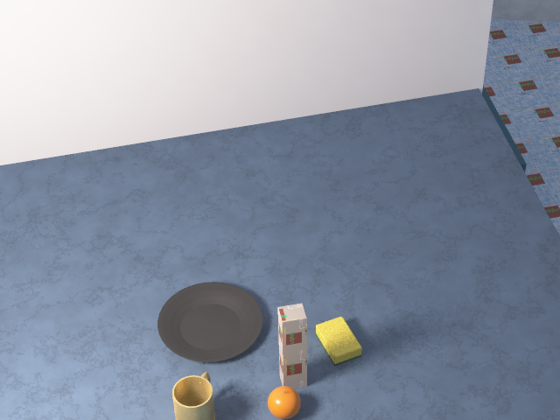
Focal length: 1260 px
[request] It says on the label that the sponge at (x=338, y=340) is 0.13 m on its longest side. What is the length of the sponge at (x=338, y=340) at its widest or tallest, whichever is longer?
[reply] 0.13 m.
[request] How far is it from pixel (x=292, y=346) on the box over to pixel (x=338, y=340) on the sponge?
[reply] 0.23 m.
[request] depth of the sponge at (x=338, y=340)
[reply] 3.39 m.
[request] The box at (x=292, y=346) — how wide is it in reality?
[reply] 0.07 m.
